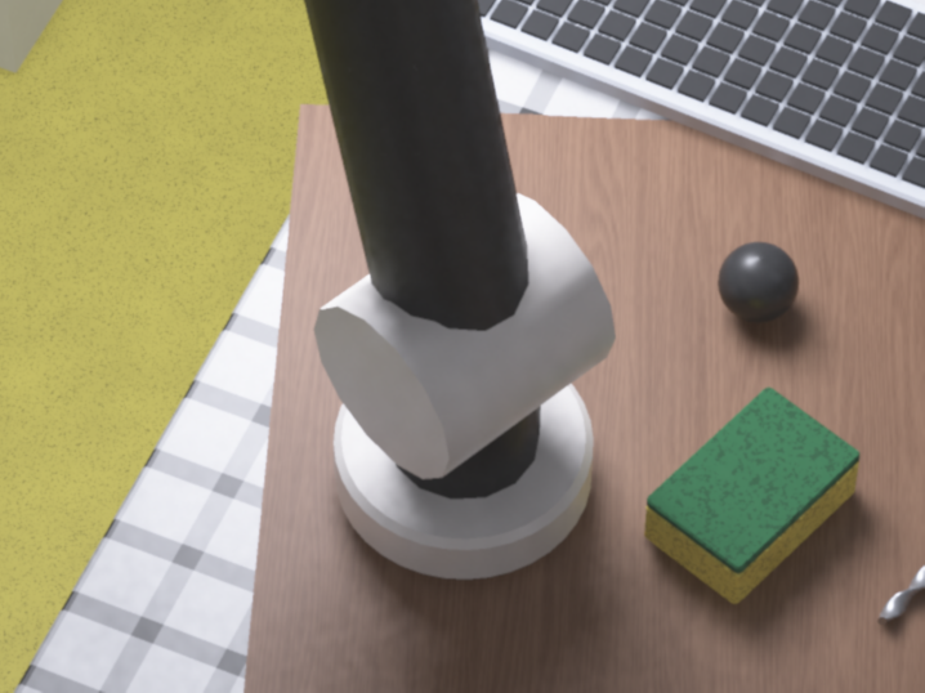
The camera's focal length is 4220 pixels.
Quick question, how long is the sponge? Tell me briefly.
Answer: Approximately 0.1 m.
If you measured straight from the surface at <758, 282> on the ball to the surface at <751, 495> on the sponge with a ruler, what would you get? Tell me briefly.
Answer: Straight line: 0.13 m.
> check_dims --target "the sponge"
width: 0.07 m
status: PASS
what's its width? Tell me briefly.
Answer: I'll go with the given 0.07 m.
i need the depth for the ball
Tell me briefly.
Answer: Depth: 2.21 m.
